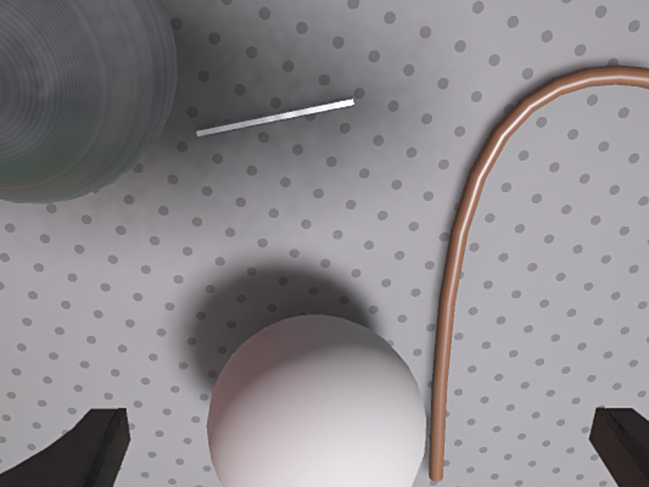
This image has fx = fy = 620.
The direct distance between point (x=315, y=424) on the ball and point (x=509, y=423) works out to 0.111 m.
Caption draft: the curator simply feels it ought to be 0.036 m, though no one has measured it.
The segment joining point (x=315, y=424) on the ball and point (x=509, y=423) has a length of 0.111 m.
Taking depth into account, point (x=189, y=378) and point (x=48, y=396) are 0.052 m apart.
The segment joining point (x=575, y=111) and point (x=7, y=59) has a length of 0.154 m.
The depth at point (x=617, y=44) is 0.181 m.
